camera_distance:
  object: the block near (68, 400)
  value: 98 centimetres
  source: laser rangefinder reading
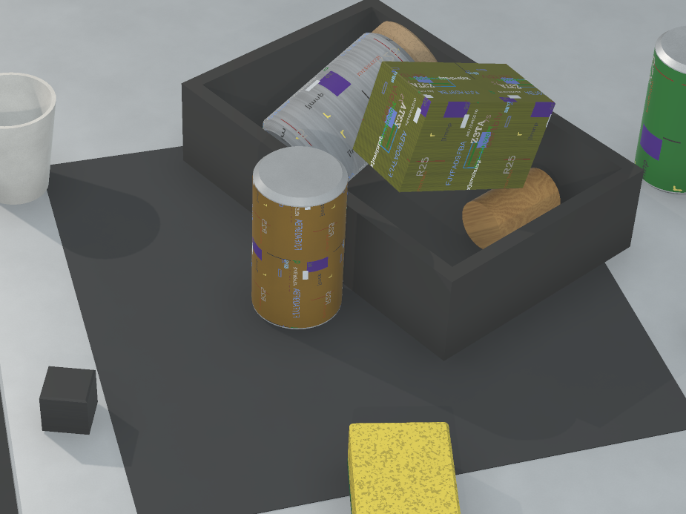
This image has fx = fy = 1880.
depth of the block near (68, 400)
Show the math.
Depth ≈ 98.0 cm (from the question)
So the depth is 98.0 cm.
